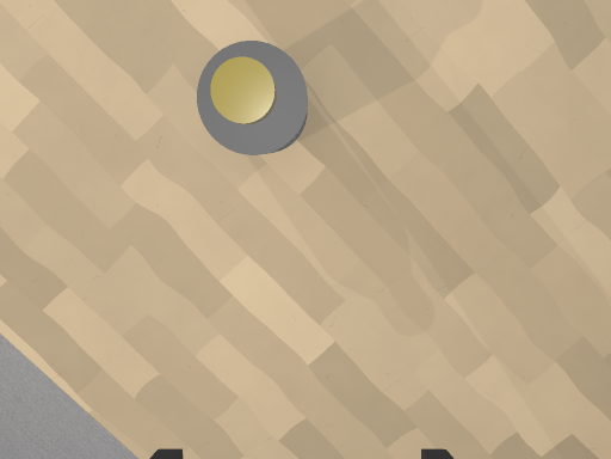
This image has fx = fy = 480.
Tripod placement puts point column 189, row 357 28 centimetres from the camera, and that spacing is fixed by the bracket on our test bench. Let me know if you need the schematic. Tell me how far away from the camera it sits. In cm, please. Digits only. 28
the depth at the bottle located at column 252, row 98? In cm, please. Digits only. 16.2
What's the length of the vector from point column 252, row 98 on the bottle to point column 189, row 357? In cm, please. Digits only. 17.6
